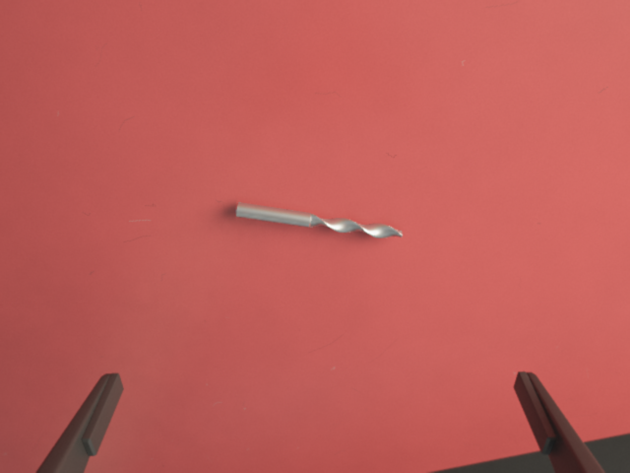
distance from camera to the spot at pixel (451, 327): 24.3 centimeters
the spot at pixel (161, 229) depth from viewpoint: 21.7 centimeters
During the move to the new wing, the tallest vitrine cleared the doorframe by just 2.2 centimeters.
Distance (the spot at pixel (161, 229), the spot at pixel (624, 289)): 21.1 centimeters
